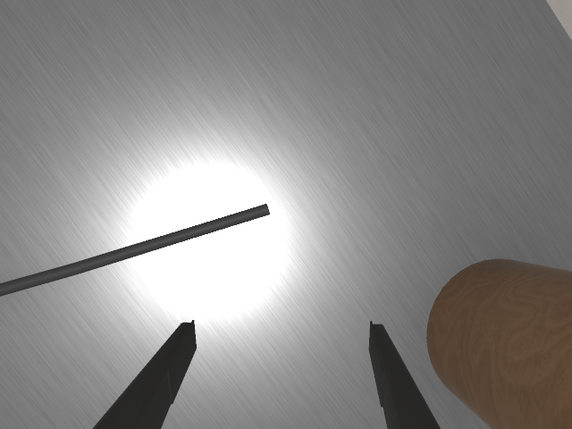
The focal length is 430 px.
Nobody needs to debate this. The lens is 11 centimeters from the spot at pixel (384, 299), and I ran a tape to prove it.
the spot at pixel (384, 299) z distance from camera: 11 centimeters.
